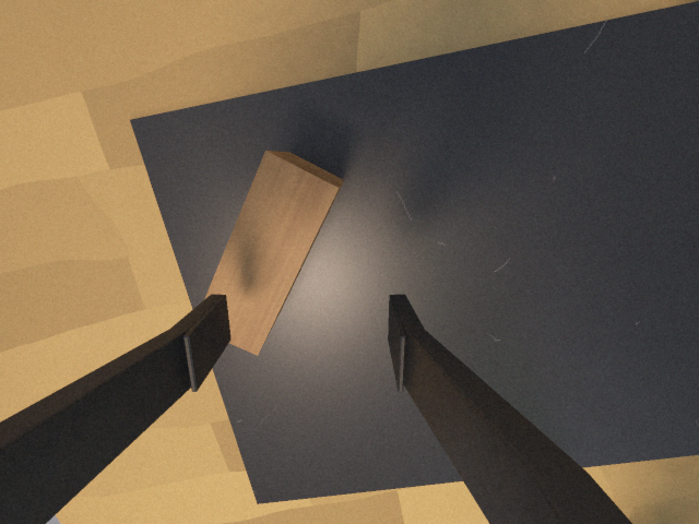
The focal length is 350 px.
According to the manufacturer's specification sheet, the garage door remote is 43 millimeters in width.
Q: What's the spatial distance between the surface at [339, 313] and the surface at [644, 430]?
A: 231 millimeters
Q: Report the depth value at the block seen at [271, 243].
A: 163 millimeters
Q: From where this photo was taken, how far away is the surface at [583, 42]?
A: 182 millimeters
